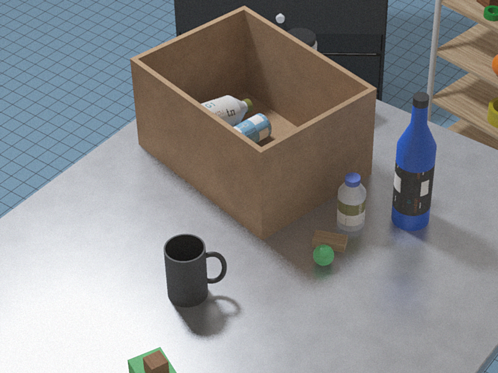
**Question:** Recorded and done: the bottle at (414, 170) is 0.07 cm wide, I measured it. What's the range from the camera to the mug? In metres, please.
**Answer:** I'd say 2.14 meters.

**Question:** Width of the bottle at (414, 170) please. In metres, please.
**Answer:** That 0.07 cm doesn't fit this picture. I'd estimate 0.07 meters.

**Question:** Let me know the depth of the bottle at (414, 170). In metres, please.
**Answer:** The camera is 2.28 meters from the bottle at (414, 170).

